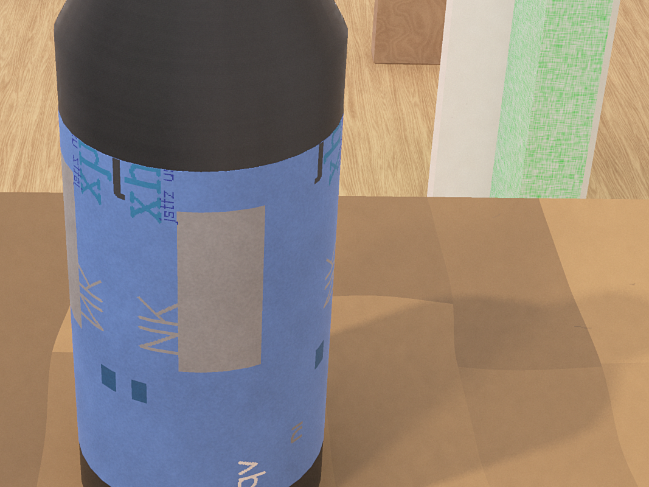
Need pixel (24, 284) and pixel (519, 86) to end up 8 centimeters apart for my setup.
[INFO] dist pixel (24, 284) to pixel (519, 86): 130 centimeters
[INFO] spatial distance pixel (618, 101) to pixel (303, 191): 224 centimeters
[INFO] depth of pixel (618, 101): 250 centimeters
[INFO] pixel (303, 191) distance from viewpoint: 33 centimeters
